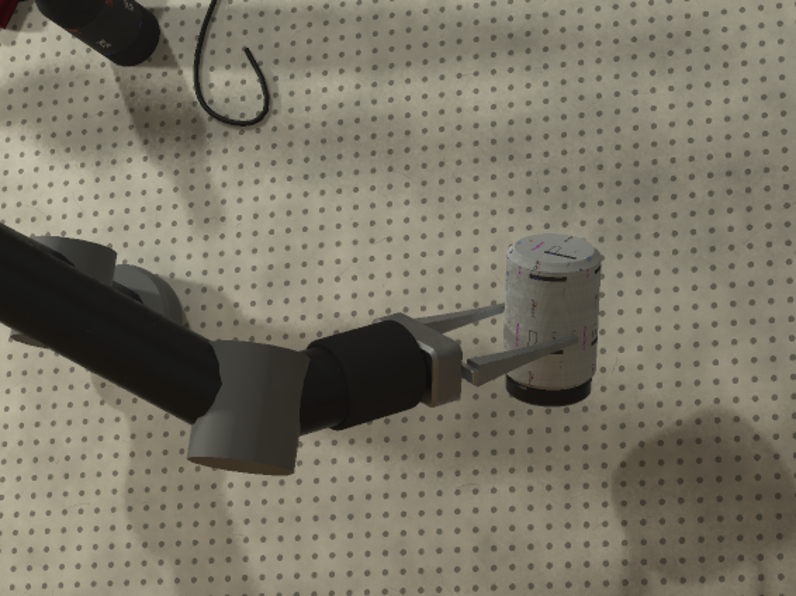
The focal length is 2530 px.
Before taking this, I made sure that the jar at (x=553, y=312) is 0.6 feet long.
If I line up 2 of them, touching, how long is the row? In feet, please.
1.2 feet
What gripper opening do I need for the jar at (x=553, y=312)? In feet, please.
about 0.3 feet
